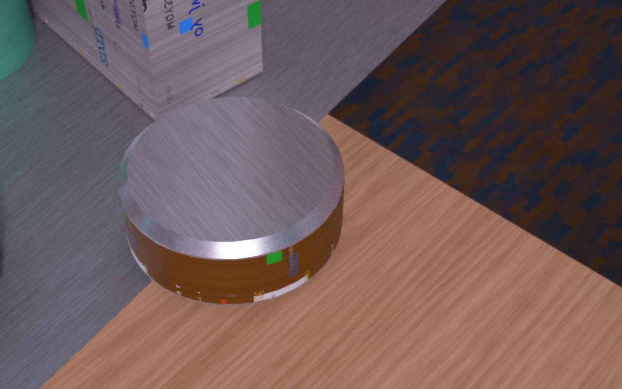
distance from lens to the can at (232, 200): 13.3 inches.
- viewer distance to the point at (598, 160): 64 inches
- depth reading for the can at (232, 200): 13.3 inches
